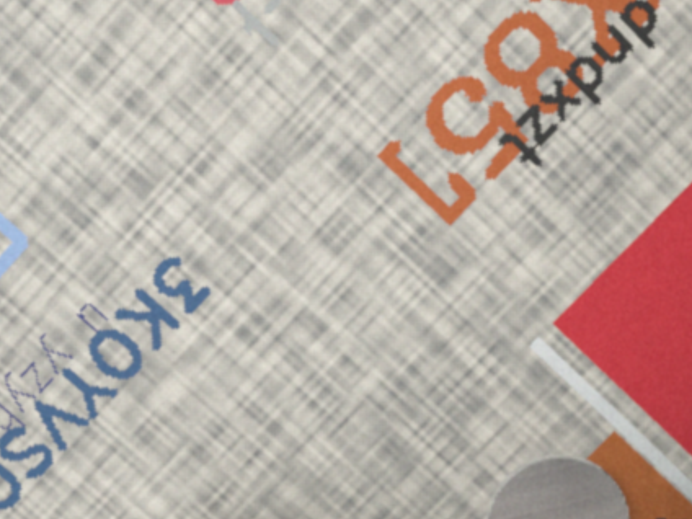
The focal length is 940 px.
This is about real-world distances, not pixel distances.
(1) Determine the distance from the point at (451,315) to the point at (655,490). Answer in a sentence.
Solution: They're about 0.049 m apart.
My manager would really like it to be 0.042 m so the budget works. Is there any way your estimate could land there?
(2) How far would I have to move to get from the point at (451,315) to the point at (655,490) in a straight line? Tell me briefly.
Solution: Around 0.049 m, point to point.
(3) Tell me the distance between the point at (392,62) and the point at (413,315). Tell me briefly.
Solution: Roughly 0.043 m in a straight line.
